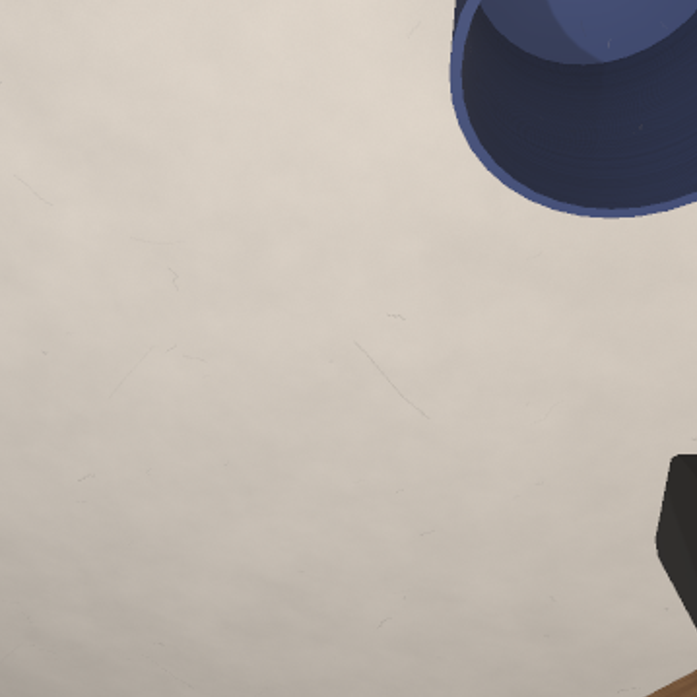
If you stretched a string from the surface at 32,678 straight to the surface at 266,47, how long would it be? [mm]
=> ~638 mm
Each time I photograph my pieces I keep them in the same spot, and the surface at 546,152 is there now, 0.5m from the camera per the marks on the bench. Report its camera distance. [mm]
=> 500 mm
